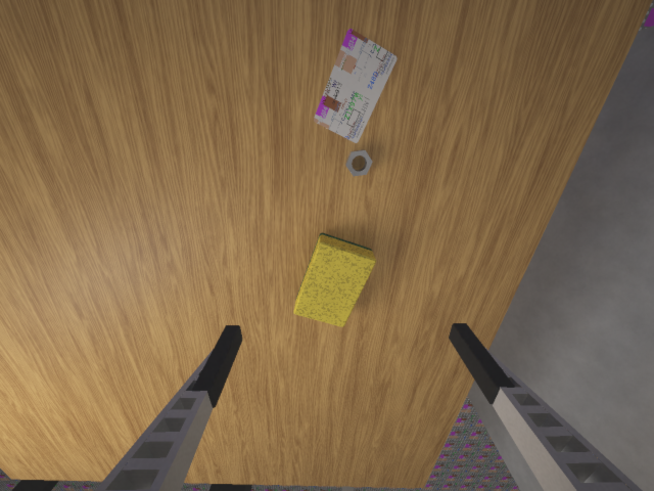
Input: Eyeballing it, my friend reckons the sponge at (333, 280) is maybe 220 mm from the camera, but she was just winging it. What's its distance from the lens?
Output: 296 mm
